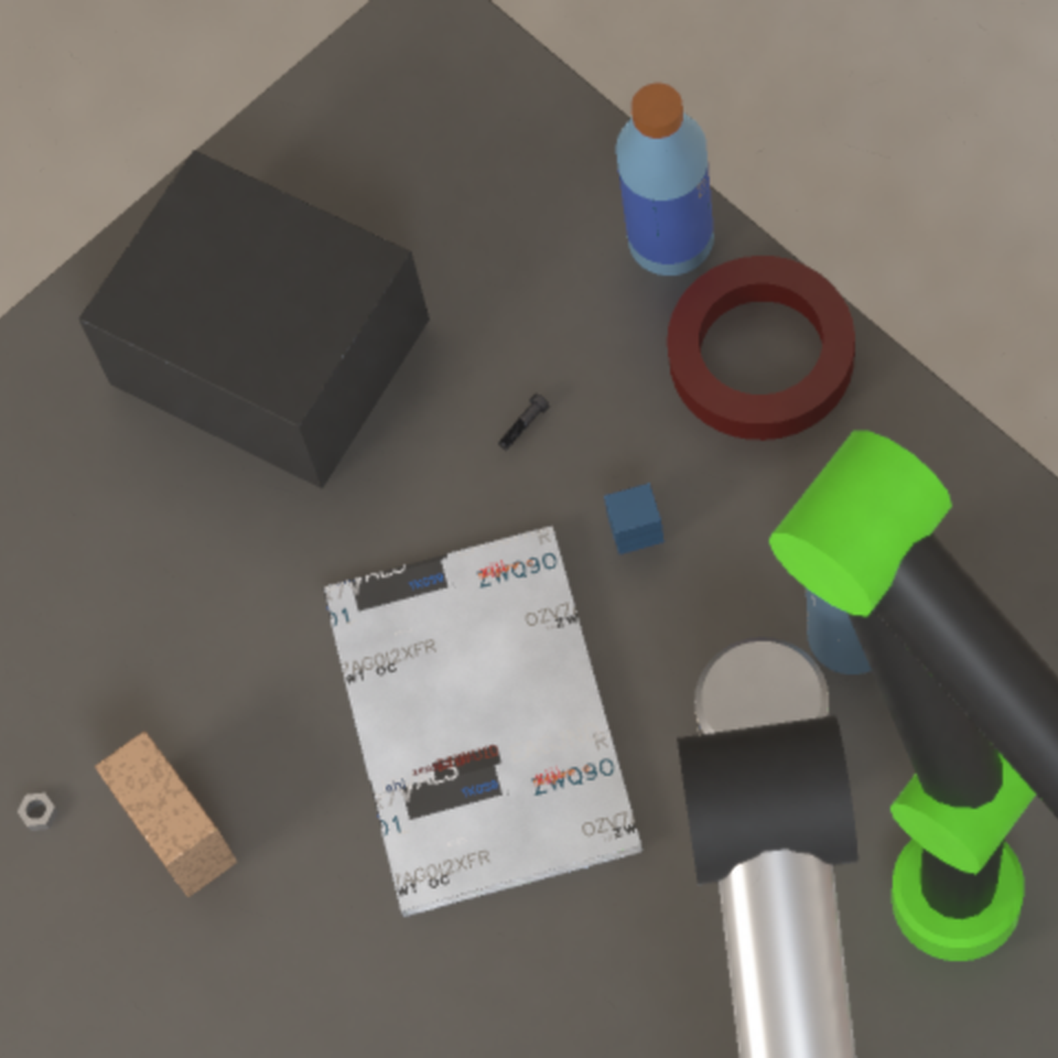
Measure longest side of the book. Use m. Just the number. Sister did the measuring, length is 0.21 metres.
0.21
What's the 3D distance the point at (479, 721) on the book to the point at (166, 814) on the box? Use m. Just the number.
0.19
